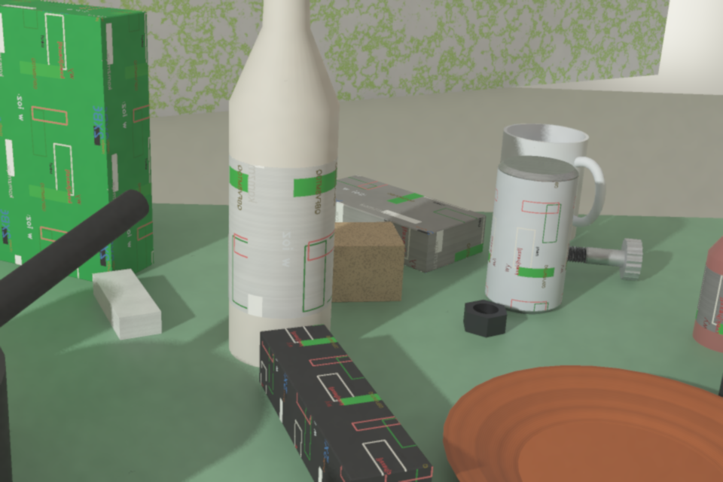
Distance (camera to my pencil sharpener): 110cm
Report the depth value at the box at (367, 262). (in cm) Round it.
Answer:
About 78cm from the camera.
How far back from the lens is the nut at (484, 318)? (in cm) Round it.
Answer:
It's roughly 73cm from the lens.
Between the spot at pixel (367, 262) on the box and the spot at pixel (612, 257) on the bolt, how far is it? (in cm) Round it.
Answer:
It comes to 24cm.
